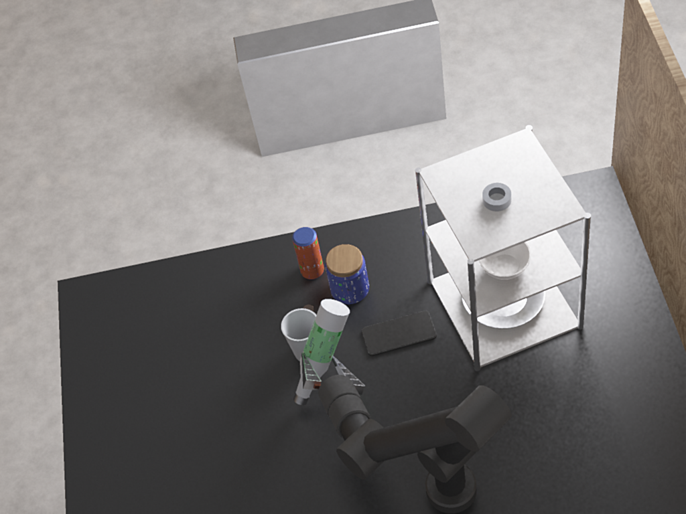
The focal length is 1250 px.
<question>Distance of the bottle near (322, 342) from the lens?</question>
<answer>about 251cm</answer>
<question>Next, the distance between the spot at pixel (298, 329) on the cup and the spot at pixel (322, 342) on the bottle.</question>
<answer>about 18cm</answer>
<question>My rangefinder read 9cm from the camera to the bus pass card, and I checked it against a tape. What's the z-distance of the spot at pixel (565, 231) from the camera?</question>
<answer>about 281cm</answer>
